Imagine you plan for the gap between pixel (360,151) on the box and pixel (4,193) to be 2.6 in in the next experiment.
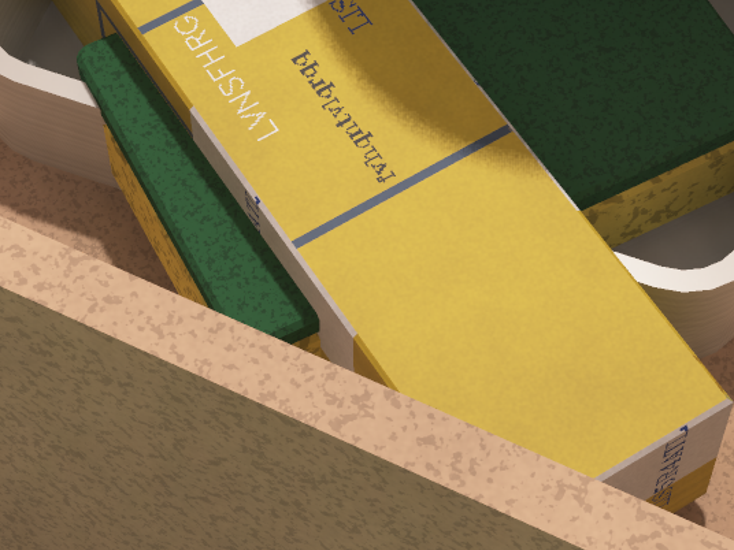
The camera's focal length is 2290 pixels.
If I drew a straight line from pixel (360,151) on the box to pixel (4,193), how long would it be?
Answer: Estimated: 3.1 in.
